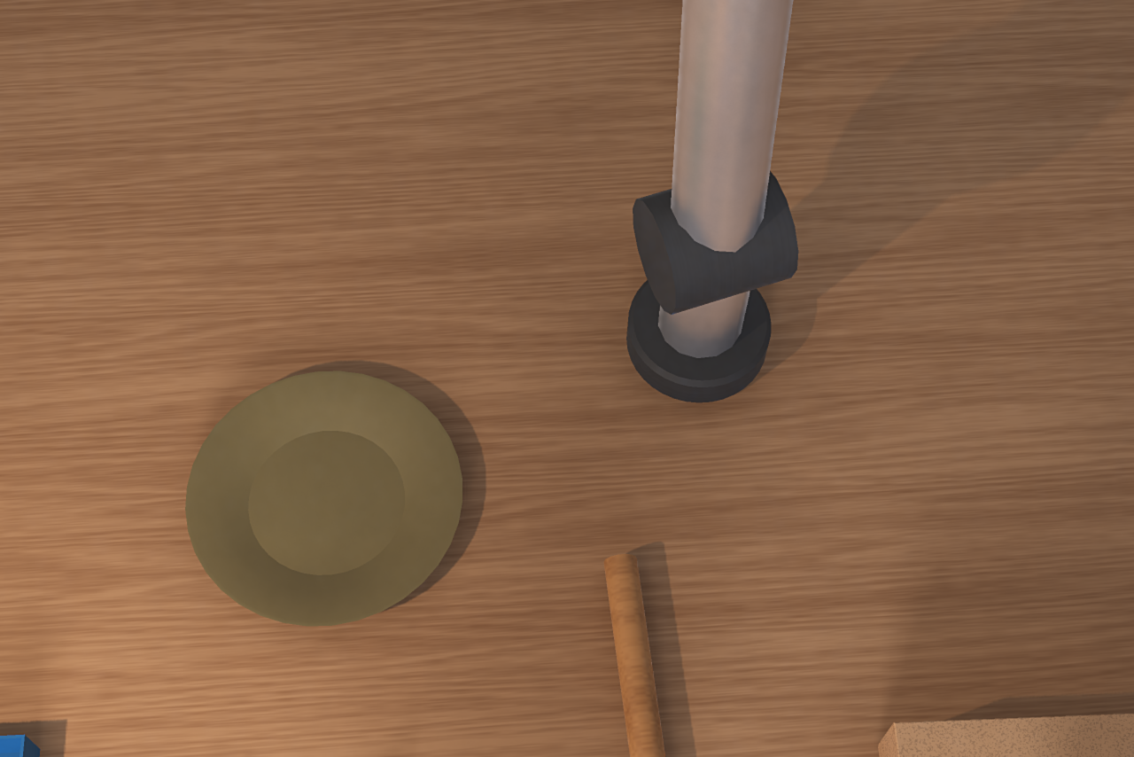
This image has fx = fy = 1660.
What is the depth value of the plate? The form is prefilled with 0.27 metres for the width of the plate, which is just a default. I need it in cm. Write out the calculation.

Real span ≈ 20.8 cm
Endpoints: (186, 499), (462, 499)
Apparent span = 462 − 186 = 276 px
Depth = focal length × real span ÷ apparent span = 1660 × 20.8 ÷ 276 = 125.1 cm
